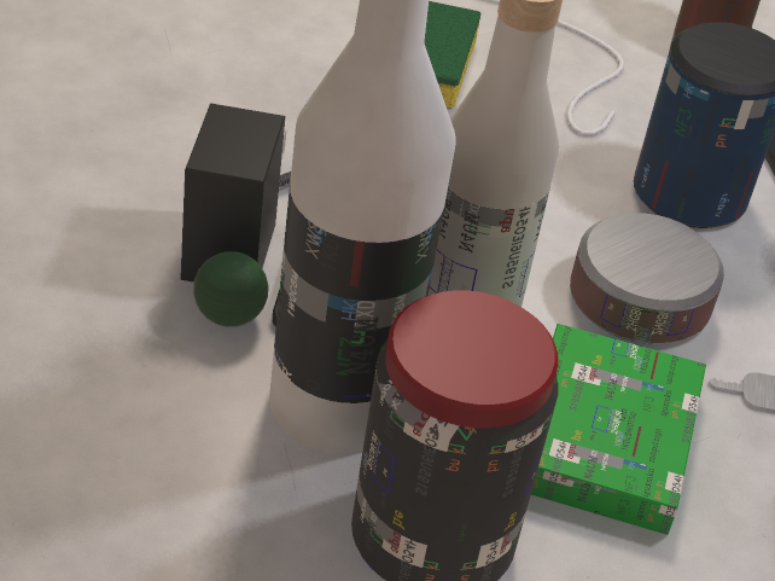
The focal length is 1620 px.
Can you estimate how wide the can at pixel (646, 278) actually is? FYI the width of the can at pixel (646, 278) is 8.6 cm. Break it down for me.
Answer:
Real span ≈ 8.6 cm, as given
Answer: 8.6 cm
